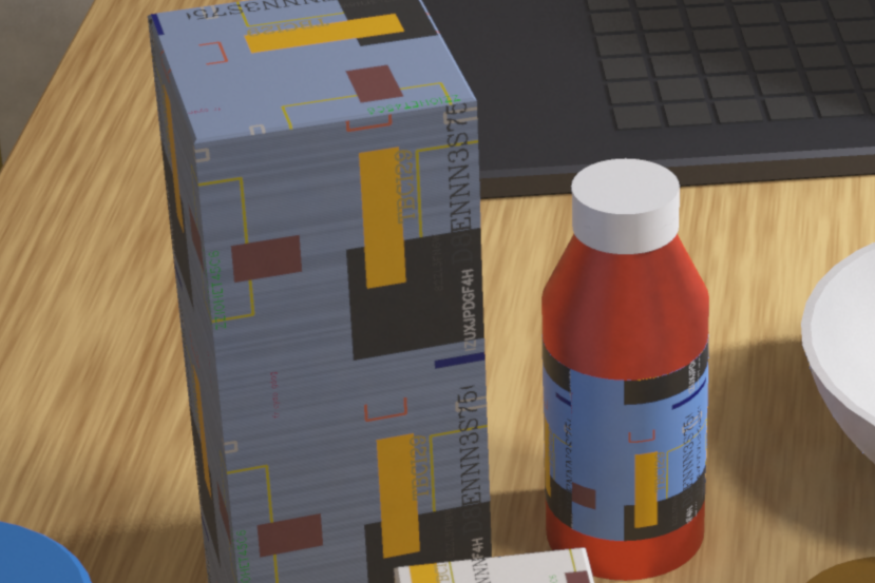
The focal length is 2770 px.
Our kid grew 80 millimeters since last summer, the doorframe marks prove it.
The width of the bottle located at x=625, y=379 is 47 millimeters.
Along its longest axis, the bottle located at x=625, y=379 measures 128 millimeters.
